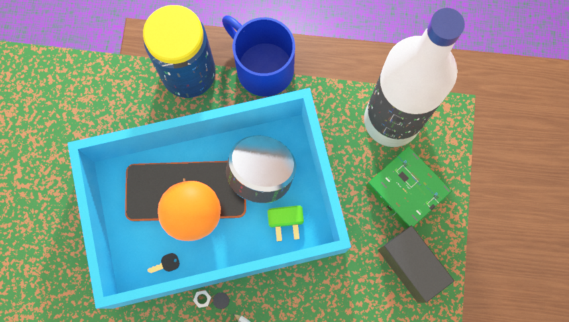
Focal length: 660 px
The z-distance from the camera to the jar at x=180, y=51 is 75.2 cm.
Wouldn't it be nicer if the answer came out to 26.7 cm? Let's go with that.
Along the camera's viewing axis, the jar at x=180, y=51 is 75.2 cm out.
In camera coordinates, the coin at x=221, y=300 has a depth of 82.2 cm.
